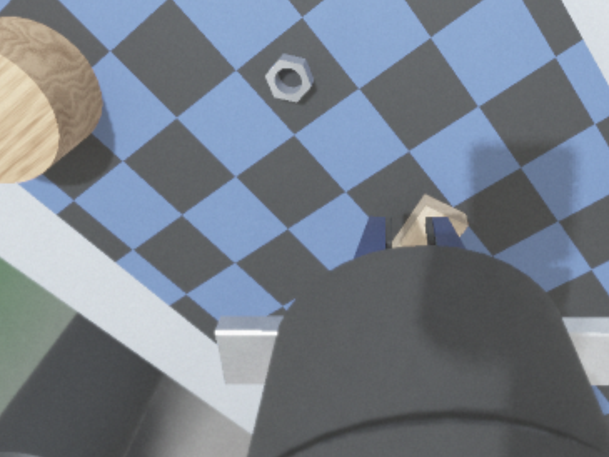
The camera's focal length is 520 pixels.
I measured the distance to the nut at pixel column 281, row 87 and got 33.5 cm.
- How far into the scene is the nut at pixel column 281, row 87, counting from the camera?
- I'll go with the given 33.5 cm.
